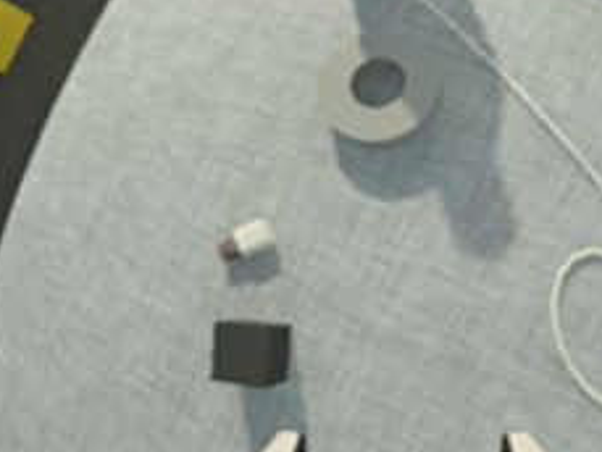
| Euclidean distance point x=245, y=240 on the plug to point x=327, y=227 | 2 inches. |
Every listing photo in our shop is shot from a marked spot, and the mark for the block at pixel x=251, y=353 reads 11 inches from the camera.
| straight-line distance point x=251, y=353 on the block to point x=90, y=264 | 6 inches. |
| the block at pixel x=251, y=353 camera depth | 11 inches. |
